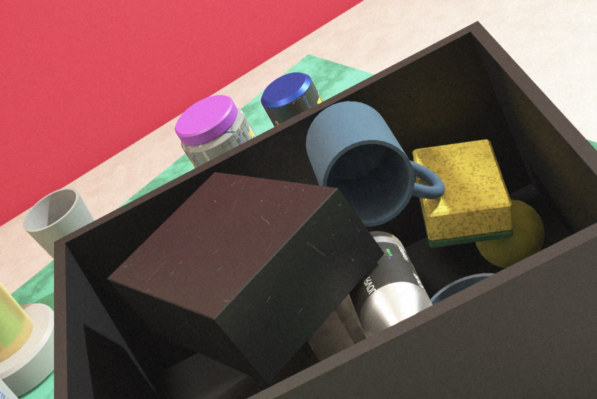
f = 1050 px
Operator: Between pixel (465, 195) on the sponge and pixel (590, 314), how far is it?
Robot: around 19.1cm
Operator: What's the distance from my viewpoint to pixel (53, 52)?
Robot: around 321.6cm
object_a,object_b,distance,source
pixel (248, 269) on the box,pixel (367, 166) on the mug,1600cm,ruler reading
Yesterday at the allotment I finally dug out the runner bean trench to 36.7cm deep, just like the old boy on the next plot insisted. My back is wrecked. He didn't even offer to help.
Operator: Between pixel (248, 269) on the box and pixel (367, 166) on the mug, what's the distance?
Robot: It looks closer to 19.9cm, so I'd double-check that 1600cm.
